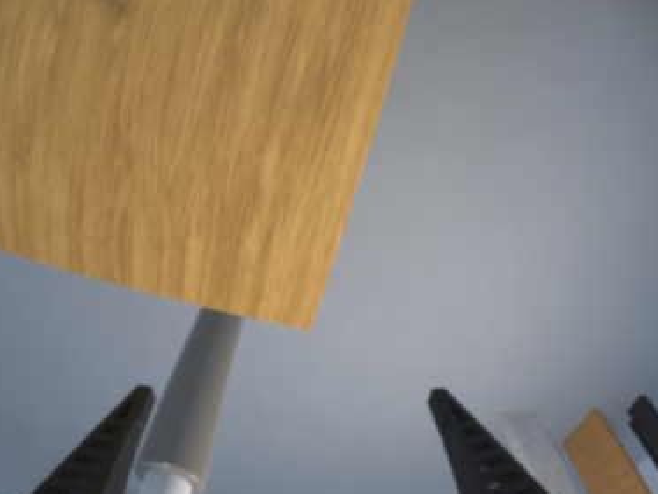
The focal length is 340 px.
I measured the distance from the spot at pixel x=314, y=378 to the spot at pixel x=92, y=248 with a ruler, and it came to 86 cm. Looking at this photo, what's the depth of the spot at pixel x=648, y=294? 94.3 cm
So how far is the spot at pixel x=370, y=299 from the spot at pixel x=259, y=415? 53.7 cm
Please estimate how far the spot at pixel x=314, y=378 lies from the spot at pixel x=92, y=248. 86 cm
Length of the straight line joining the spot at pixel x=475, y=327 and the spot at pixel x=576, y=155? 55.9 cm
